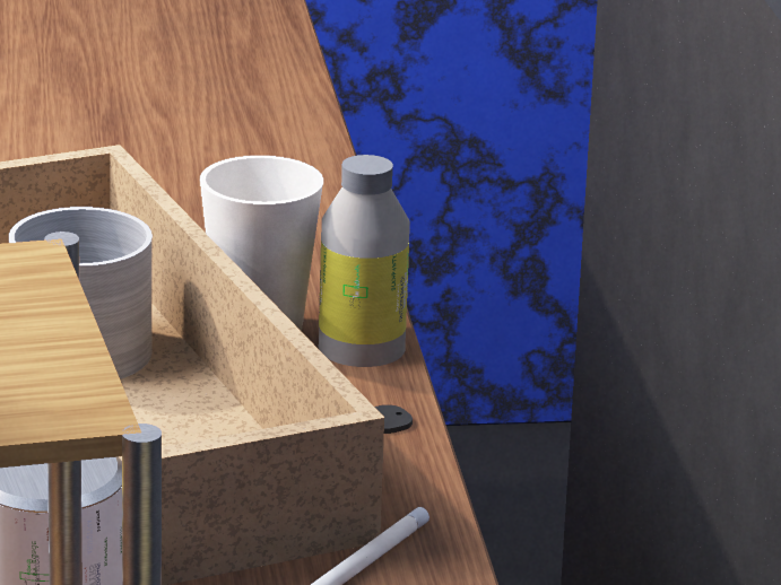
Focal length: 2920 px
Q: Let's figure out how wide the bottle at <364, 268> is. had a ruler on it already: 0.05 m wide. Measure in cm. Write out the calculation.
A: Real span ~ 5.0 cm (your figure)
Answer: 5.0 cm
